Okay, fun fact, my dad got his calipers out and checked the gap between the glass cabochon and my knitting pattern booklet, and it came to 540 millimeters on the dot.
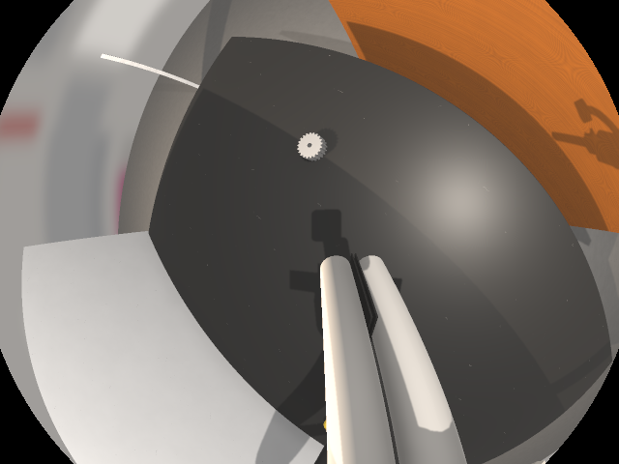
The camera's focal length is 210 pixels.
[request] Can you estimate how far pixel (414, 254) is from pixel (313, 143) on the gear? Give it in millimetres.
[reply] 188
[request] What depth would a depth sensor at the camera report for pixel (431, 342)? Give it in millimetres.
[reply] 217
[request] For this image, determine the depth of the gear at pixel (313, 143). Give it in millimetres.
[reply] 251
